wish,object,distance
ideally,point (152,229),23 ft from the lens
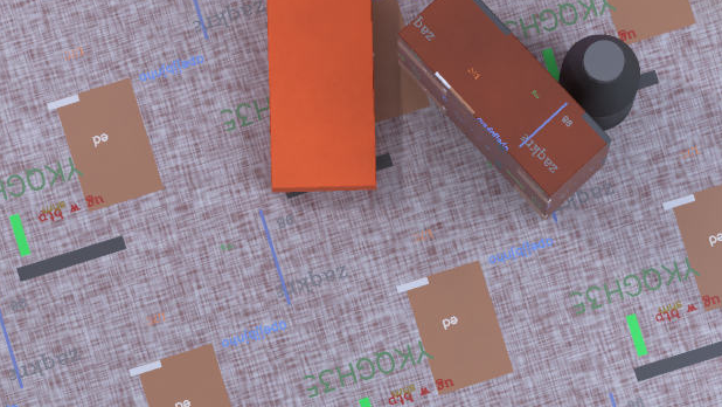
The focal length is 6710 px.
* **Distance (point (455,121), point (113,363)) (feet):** 1
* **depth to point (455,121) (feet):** 17
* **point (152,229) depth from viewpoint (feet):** 17
